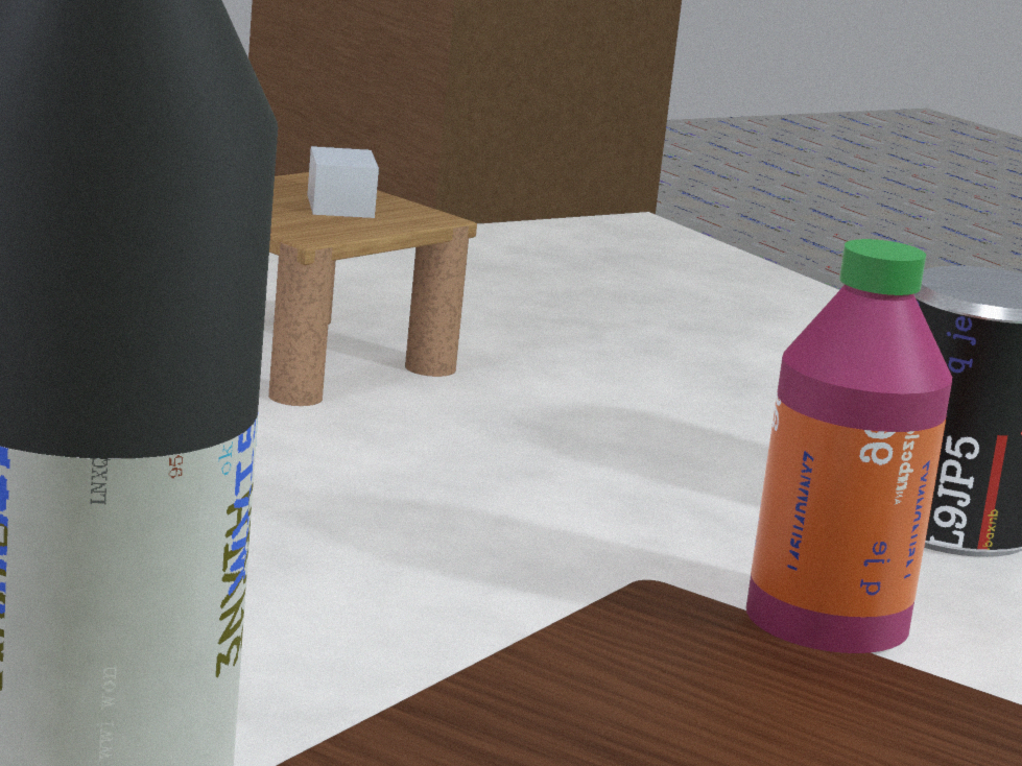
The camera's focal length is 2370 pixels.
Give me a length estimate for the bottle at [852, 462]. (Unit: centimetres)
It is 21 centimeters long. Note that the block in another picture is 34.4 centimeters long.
21 centimeters
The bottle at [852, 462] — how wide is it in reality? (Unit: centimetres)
Around 8.4 centimeters
